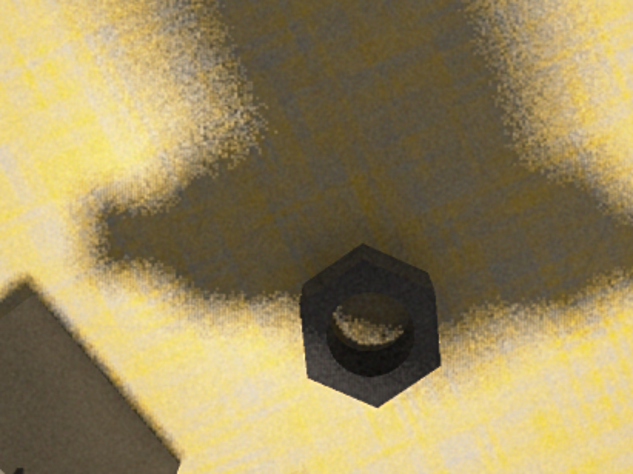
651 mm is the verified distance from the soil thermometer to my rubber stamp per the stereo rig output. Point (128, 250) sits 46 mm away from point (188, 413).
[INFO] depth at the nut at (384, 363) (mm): 199
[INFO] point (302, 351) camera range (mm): 210
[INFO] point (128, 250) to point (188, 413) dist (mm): 46
